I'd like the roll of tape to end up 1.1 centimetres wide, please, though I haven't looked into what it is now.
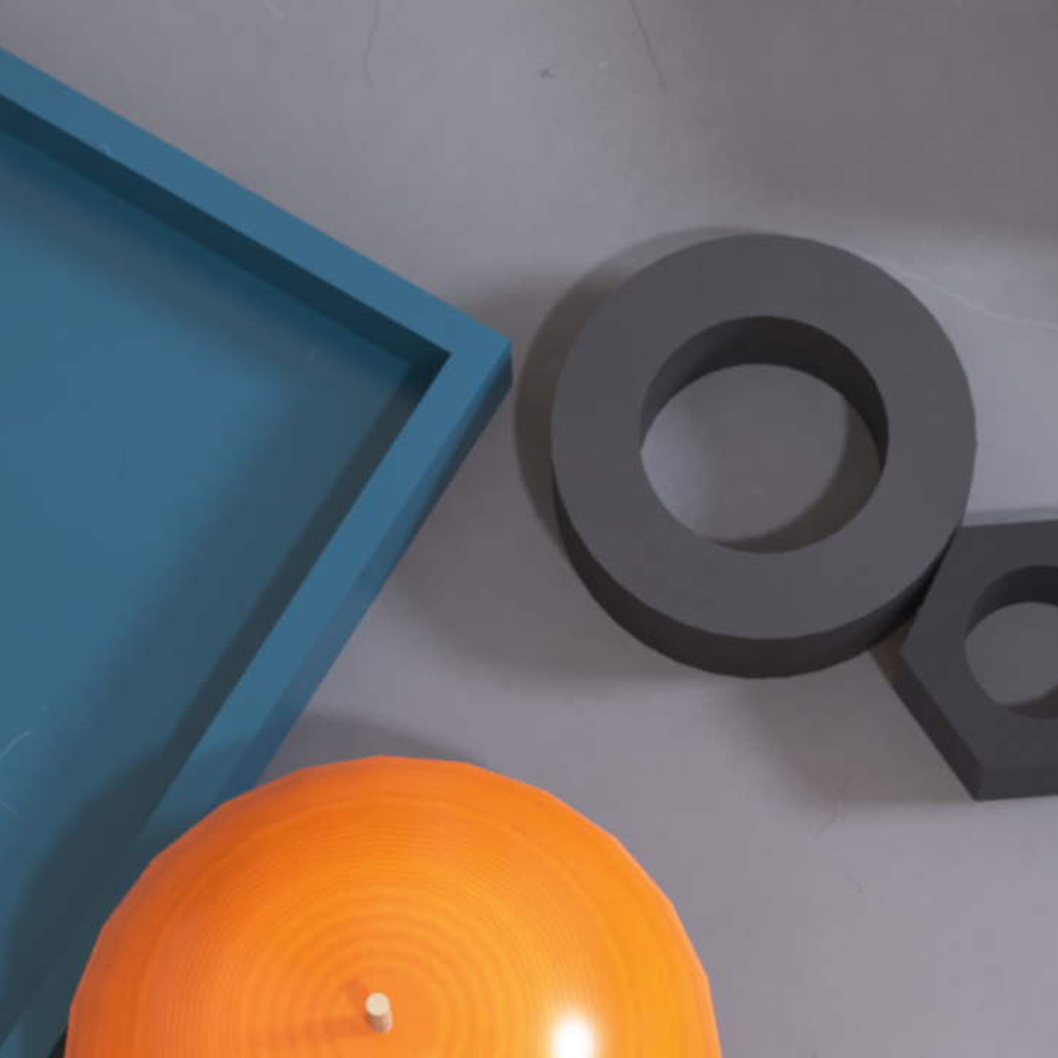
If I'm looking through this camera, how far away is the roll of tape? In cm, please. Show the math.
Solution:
Real size ≈ 5.4 cm
Edge pixels: (553, 456), (974, 456)
Size in the image = 974 − 553 = 421 px
Focal length ≈ 4990 px
Distance = focal length × real size ÷ size in the image = 4990 × 5.4 ÷ 421 = 64.0 cm
